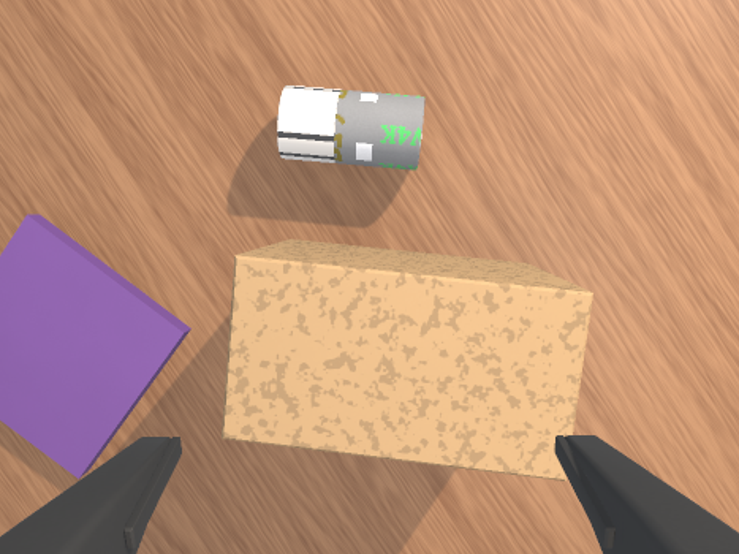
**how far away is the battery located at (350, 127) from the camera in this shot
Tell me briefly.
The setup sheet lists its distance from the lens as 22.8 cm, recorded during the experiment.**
The depth is 22.8 cm.

